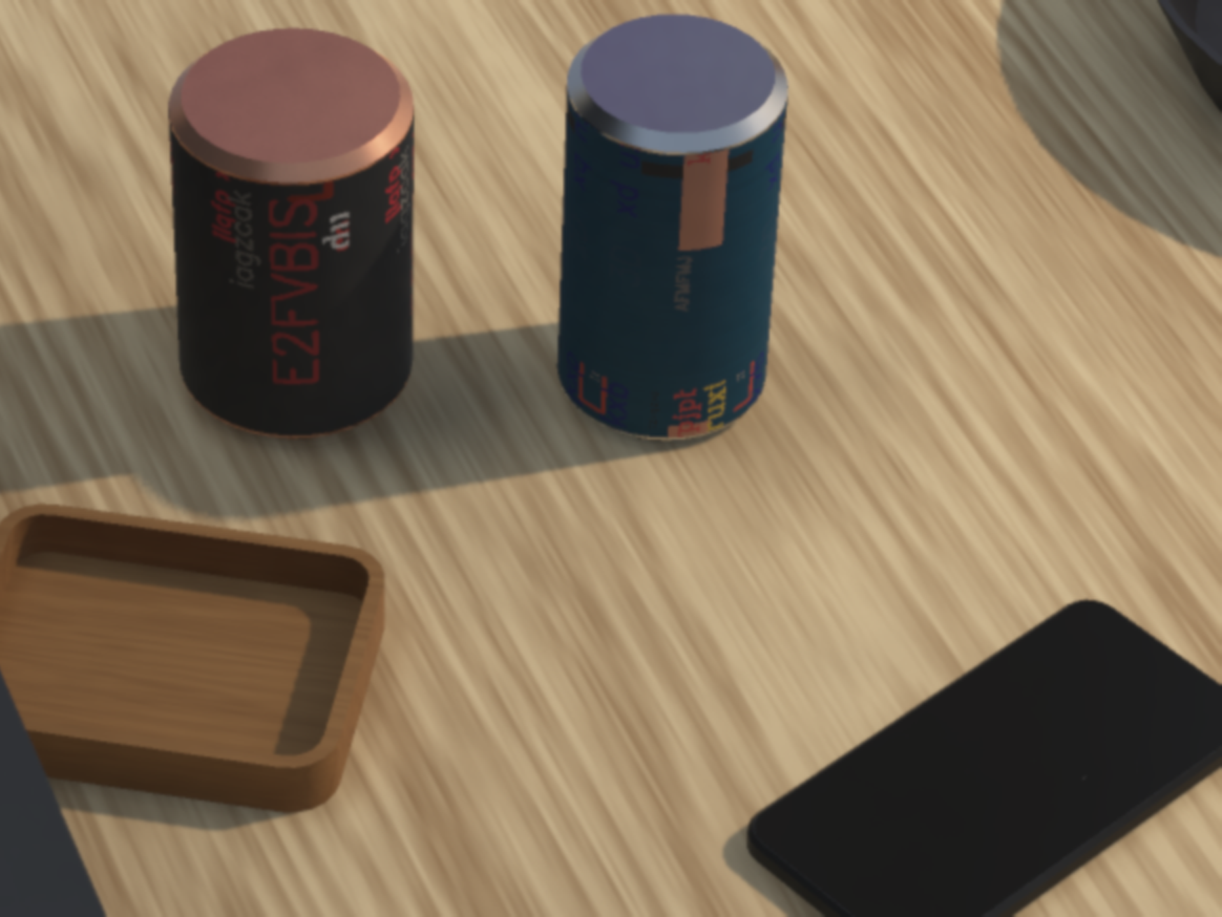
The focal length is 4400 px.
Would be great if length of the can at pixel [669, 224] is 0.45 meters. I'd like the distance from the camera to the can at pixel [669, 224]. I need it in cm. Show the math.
Real span ≈ 13.2 cm
Edges: (652, 438), (682, 17)
Span in pixels = √((682 - 652)² + (438 - 17)²) = 422 px
Distance = focal length × real span / span in pixels = 4400 × 13.2 / 422 = 137.6 cm
